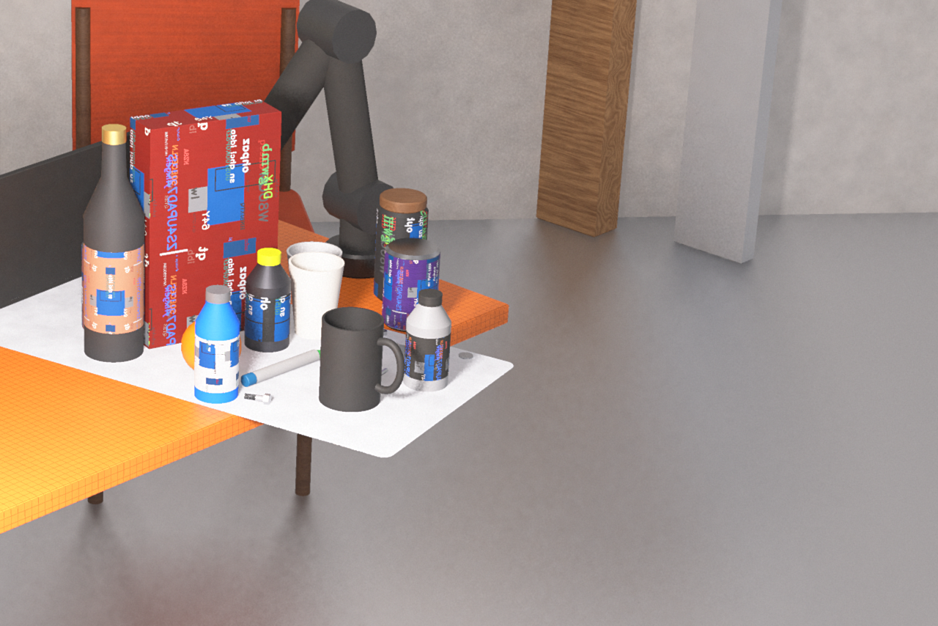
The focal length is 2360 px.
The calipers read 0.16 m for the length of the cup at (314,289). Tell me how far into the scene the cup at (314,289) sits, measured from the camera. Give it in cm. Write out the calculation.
True span ~ 16.0 cm, as given
Edge pixels: (316, 252), (316, 339)
Apparent span = 339 - 252 = 87 px
Distance = focal length * true span / apparent span = 2360 * 16.0 / 87 = 434.0 cm
